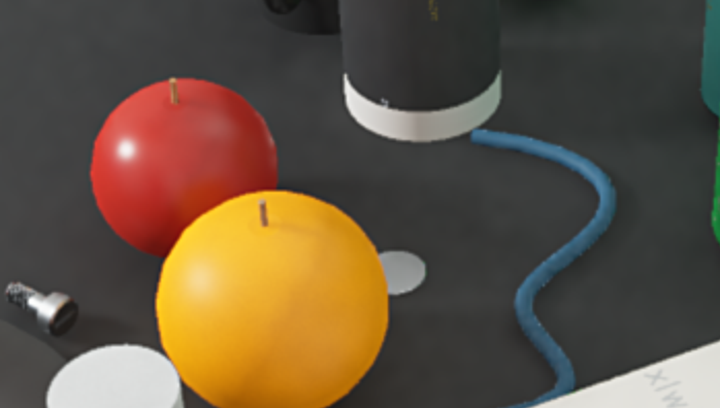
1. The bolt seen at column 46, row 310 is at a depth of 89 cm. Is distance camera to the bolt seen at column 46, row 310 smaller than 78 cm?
no
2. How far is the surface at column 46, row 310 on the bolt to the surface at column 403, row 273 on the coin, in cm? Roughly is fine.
17
